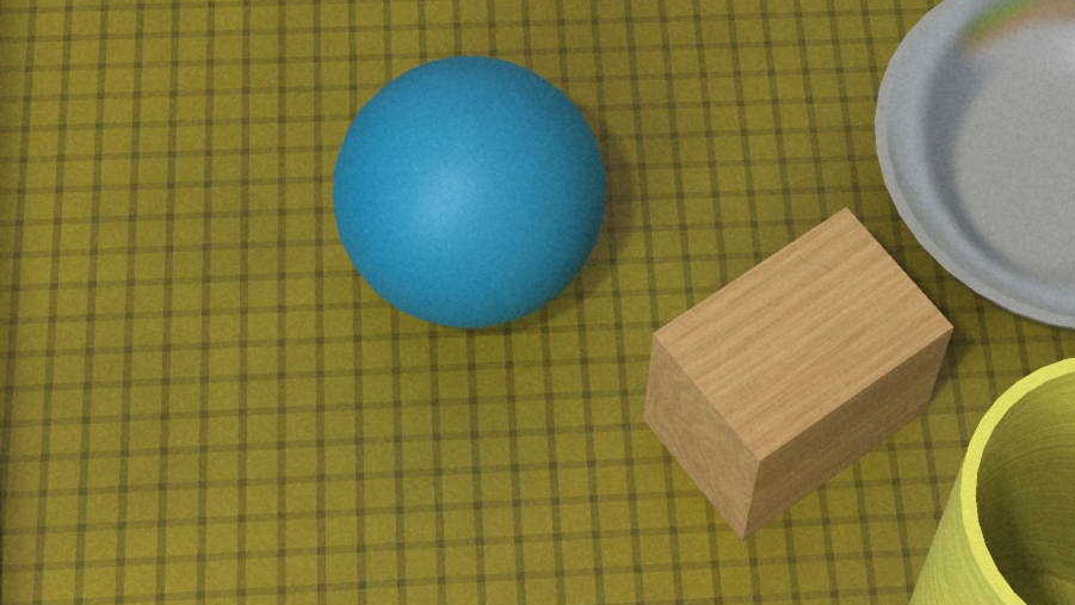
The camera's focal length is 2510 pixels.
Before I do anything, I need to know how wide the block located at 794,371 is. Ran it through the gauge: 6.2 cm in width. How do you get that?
True size ≈ 6.2 cm (from the question)
So the width is 6.2 cm.
